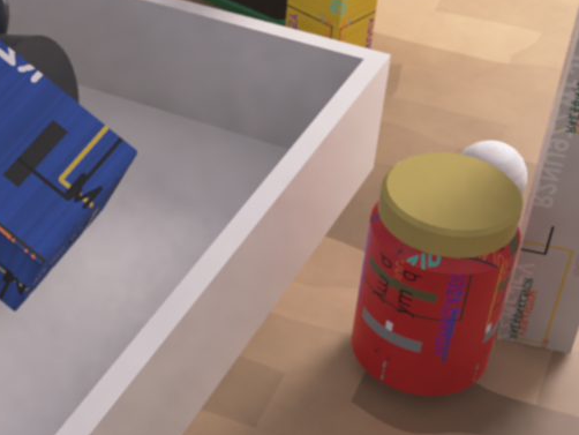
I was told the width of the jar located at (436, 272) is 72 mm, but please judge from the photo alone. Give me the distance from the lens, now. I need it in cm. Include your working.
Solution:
True size ≈ 6.2 cm
Endpoints: (365, 256), (507, 291)
Size in pixels = √((507 - 365)² + (291 - 256)²) = 146 px
Focal length ≈ 1180 px
Depth = focal length × true size / size in pixels = 1180 × 6.2 / 146 = 50.1 cm
